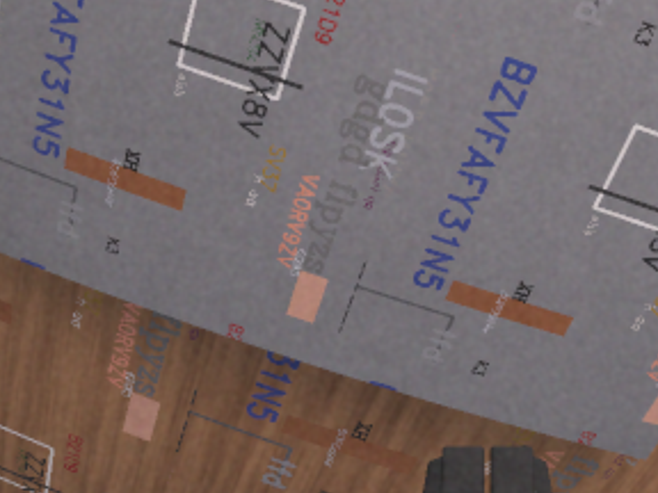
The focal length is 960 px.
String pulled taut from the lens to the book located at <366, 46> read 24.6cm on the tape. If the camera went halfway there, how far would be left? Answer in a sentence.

Going by the figure you gave, it's 12.3cm.

